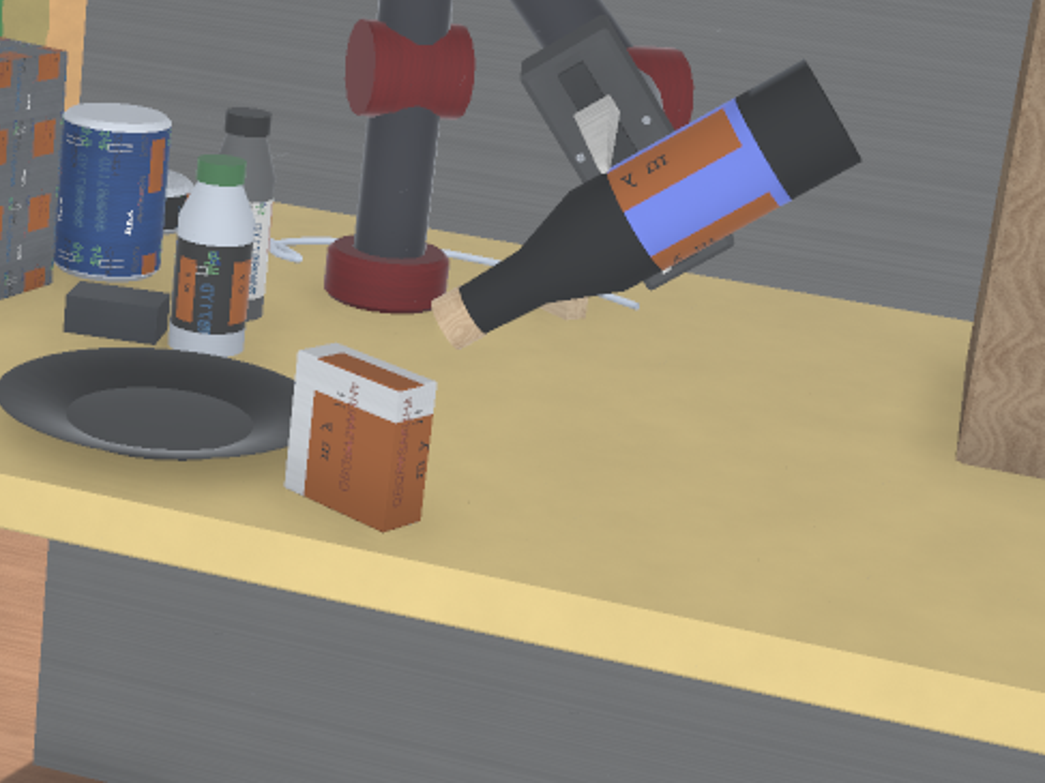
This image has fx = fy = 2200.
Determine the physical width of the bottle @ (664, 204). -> Probably around 57 millimeters.
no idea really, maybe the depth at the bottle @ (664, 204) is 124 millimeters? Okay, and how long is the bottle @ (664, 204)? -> Roughly 231 millimeters.
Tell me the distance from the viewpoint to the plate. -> 1253 millimeters from the camera.
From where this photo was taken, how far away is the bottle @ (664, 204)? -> I'd say 1113 millimeters.
